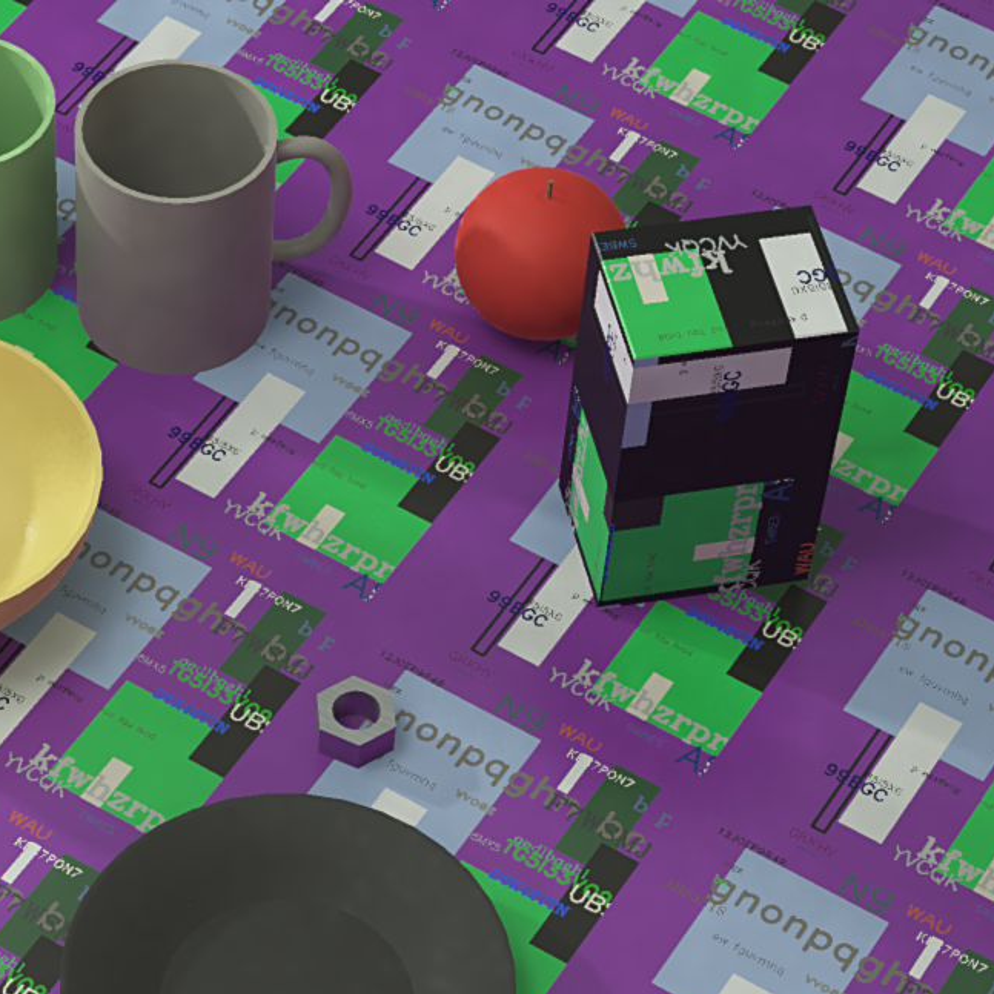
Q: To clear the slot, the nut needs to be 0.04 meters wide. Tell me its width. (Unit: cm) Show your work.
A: Distance from the camera ≈ 173.1 cm
Endpoints: (317, 725), (394, 718)
Apparent size = sqrt((394 - 317)^2 + (725 - 718)^2) = 77 px
Focal length ≈ 4110 px
True size = distance from the camera * apparent size / focal length = 173.1 * 77 / 4110 = 3.2 cm
